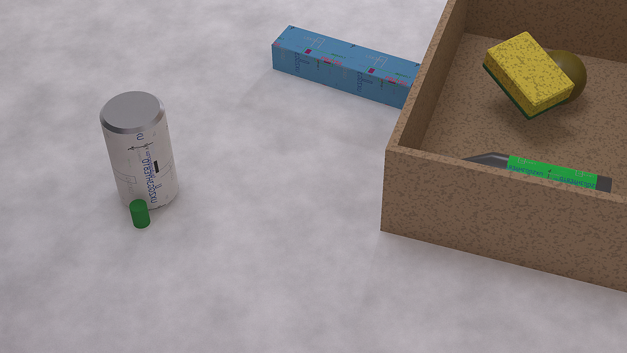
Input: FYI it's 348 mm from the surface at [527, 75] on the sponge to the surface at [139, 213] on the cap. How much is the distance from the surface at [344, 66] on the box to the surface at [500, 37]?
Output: 180 mm.
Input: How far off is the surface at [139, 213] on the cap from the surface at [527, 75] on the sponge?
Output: 348 mm.
